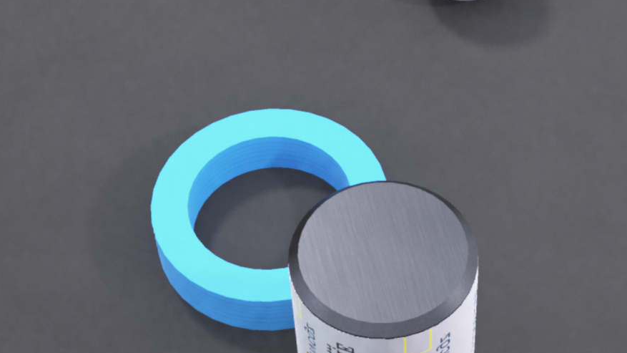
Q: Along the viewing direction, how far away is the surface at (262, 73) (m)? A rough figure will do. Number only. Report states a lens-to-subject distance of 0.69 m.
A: 0.69
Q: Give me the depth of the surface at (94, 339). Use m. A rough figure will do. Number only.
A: 0.62
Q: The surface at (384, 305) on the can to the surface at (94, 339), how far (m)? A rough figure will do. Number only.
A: 0.15
